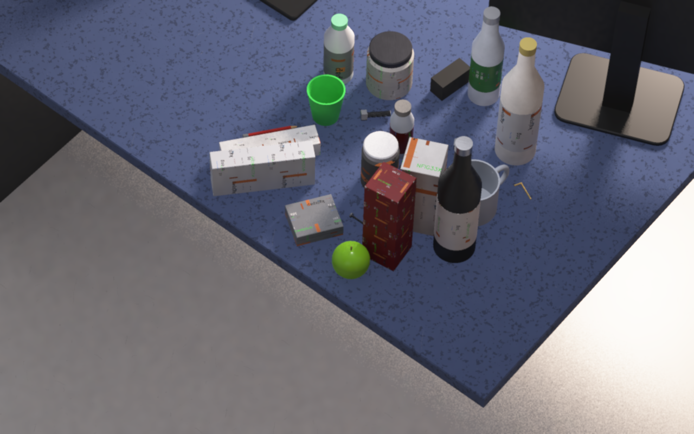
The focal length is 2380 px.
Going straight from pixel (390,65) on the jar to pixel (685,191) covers 1.14 m.
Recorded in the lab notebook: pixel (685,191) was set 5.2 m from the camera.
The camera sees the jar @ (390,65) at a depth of 4.32 m.
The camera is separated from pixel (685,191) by 5.2 m.
